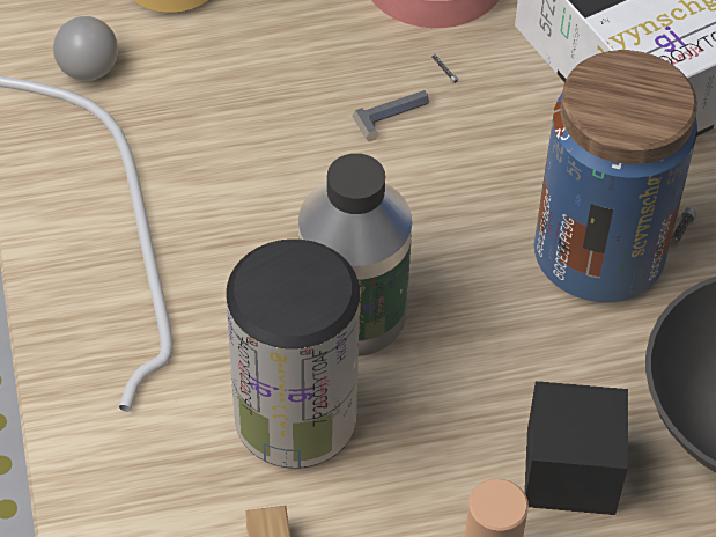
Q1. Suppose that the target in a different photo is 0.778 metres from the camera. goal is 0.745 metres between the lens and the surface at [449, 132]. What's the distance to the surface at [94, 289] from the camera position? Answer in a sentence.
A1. The depth is 1.068 metres.

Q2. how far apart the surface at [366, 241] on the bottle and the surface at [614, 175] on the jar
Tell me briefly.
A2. 0.132 metres

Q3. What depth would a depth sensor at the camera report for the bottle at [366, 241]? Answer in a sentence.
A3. The camera is 0.972 metres from the bottle at [366, 241].

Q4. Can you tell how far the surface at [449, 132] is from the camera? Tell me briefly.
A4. 1.141 metres or so.

